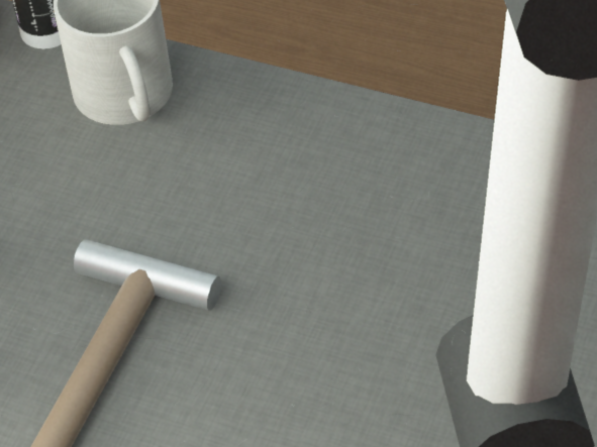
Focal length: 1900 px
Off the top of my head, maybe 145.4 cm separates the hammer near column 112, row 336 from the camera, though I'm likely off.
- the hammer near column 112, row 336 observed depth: 138.9 cm
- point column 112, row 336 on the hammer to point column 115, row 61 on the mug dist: 23.8 cm
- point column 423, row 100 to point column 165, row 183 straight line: 97 cm
